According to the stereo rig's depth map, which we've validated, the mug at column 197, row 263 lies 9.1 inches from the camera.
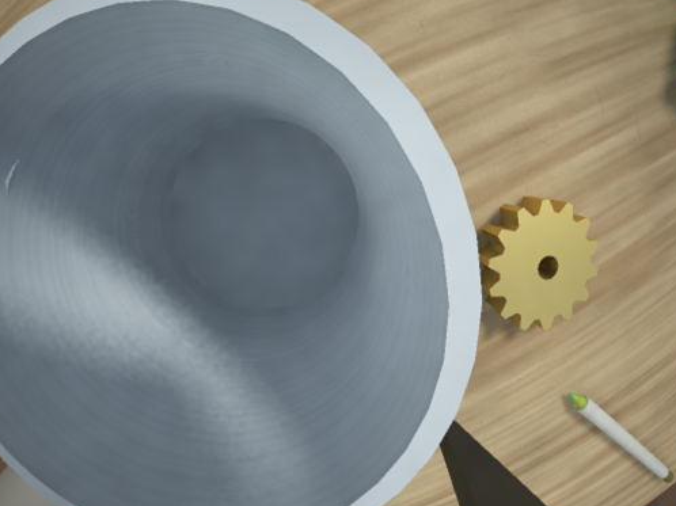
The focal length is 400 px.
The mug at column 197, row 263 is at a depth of 9.1 inches.
